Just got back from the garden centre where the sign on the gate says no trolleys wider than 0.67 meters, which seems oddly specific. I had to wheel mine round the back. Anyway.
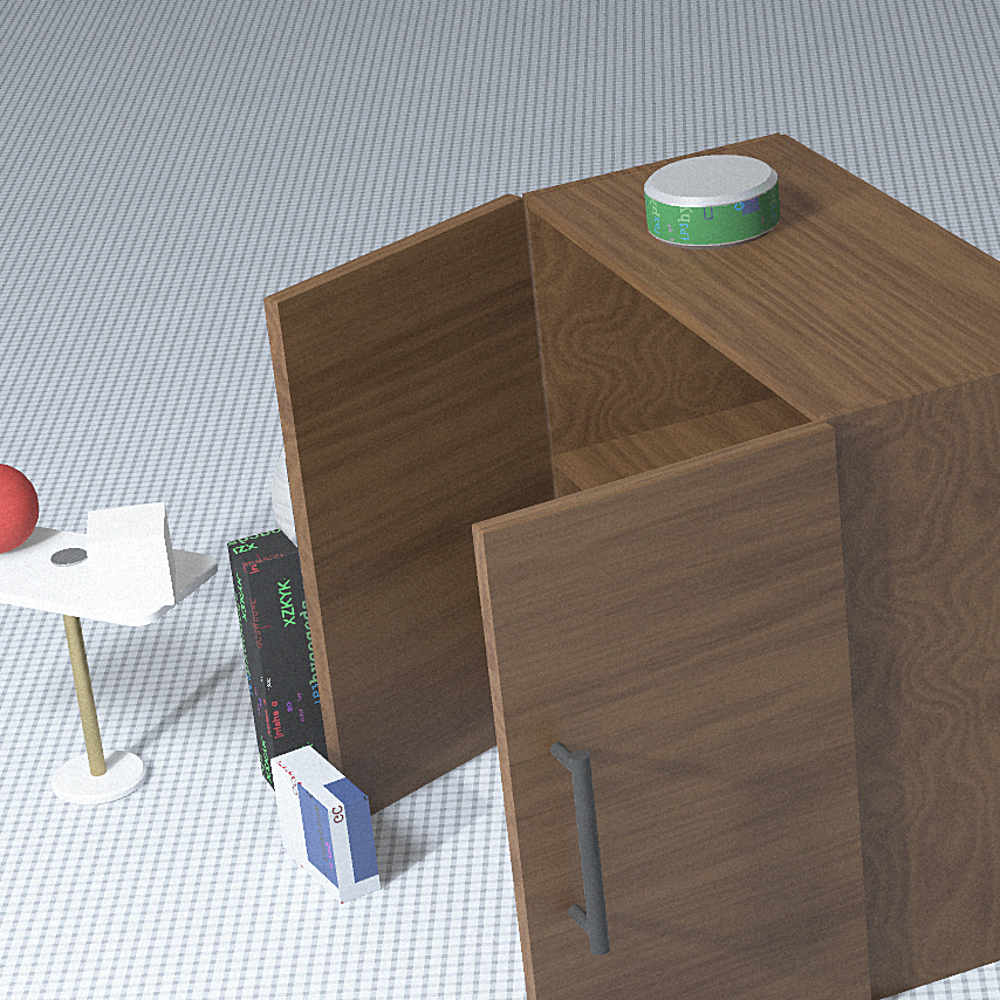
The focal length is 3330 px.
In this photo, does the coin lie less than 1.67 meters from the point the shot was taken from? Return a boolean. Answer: false
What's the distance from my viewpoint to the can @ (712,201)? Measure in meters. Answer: 2.08 meters
